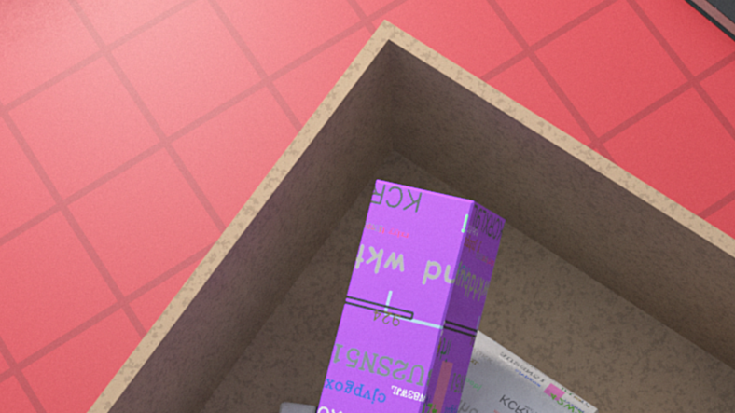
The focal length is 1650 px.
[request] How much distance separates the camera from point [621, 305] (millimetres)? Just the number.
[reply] 697
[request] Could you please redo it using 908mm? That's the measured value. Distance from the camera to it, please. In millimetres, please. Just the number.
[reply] 908
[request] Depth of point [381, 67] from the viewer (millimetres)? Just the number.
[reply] 816
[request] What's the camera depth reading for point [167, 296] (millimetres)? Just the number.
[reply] 921
